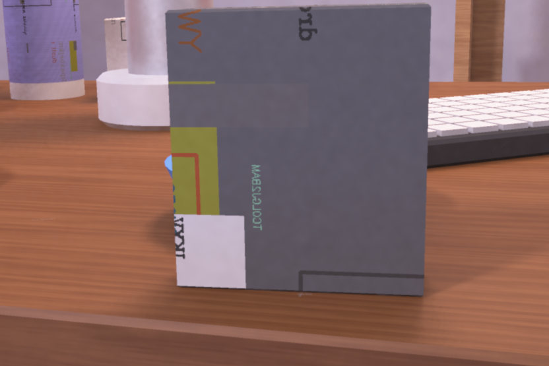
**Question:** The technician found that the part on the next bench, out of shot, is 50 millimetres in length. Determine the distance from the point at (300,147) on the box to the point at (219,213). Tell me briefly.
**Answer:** I'd say 31 millimetres.

